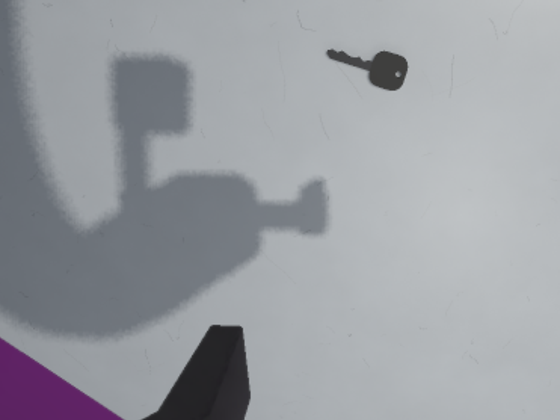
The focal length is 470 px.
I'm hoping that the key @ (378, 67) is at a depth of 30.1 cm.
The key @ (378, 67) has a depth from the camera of 28.3 cm.
